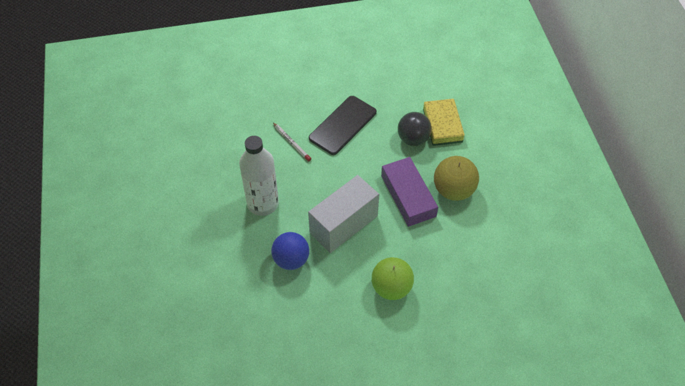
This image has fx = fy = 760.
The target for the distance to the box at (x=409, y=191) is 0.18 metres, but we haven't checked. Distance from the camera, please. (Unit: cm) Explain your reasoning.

Actual size: about 12.9 cm
Endpoints: (394, 162), (424, 220)
Apparent size = sqrt((424 - 394)^2 + (220 - 162)^2) = 65 px
Distance = focal length * actual size / apparent size = 760 * 12.9 / 65 = 150.8 cm
